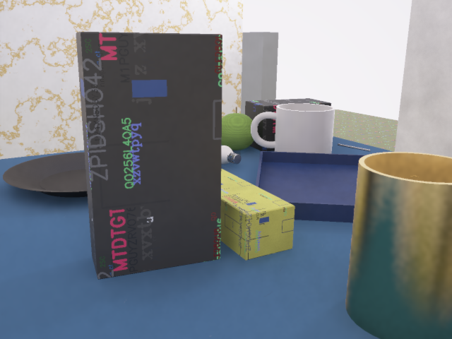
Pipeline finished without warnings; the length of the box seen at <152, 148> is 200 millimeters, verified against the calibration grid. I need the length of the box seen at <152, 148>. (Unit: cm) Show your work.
Real size ≈ 20.0 cm (your figure)
No estimate is needed, so the answer is 20.0 cm.
